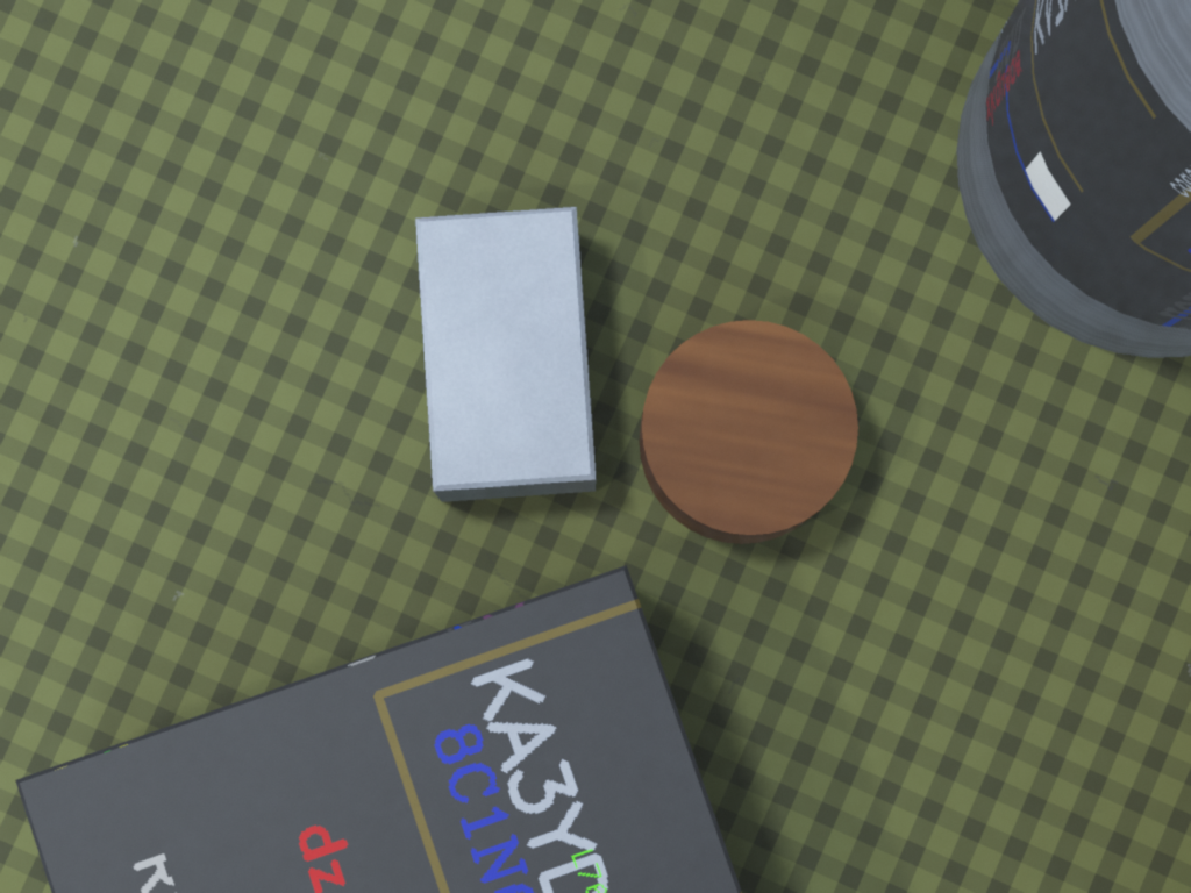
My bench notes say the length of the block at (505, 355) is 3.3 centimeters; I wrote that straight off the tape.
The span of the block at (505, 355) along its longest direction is 3.3 centimeters.
